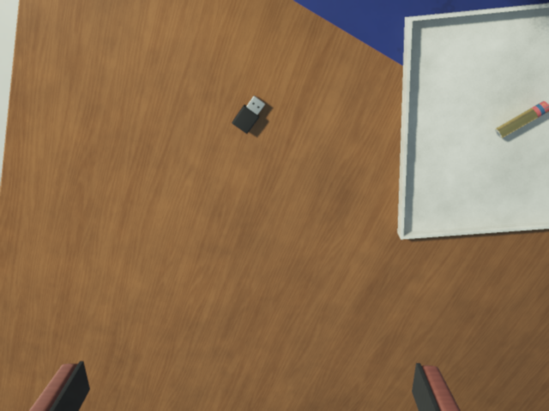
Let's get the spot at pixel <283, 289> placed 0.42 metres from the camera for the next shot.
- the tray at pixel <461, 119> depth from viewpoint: 0.38 metres
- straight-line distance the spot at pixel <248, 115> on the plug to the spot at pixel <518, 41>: 0.233 metres
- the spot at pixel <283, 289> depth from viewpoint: 0.466 metres
